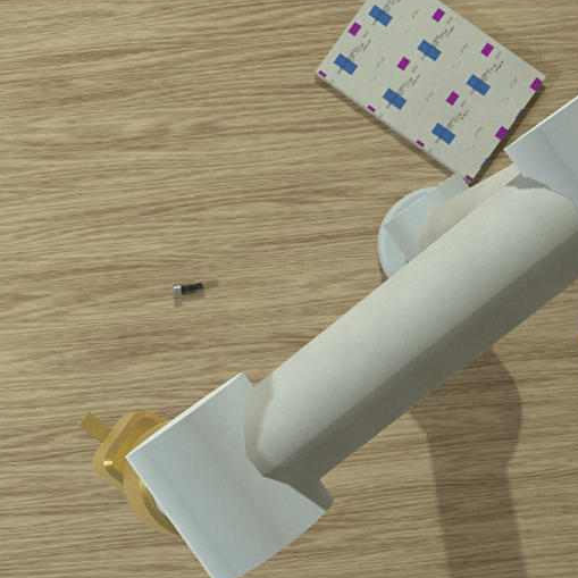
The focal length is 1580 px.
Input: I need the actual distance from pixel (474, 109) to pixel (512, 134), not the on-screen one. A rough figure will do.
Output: 4 centimetres
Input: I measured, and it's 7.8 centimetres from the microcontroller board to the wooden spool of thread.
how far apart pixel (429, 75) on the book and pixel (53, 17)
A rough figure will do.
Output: 35 centimetres
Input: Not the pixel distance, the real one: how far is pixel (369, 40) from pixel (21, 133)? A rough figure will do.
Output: 34 centimetres
